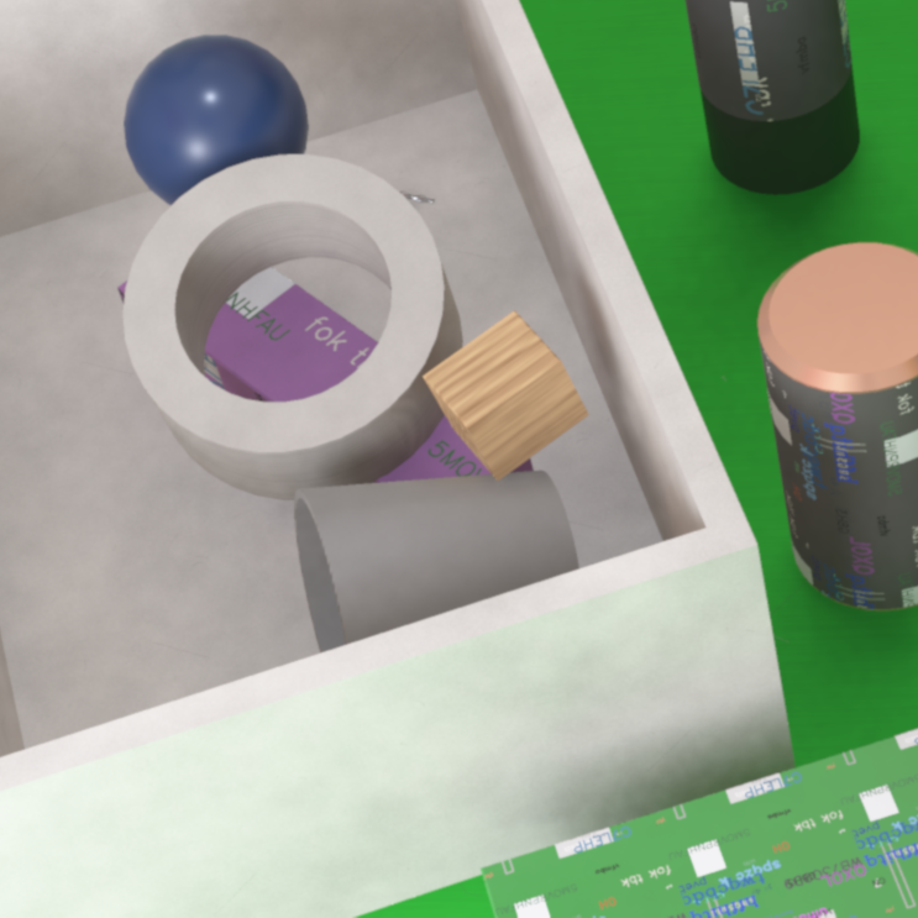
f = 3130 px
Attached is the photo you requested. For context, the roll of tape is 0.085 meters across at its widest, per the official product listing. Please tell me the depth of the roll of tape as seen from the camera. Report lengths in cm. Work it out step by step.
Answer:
Physical size: about 8.5 cm (from the question)
Edges: (139, 378), (445, 276)
Size in the image = sqrt((445 - 139)^2 + (378 - 276)^2) = 323 px
Distance = focal length * physical size / size in the image = 3130 * 8.5 / 323 = 82.4 cm
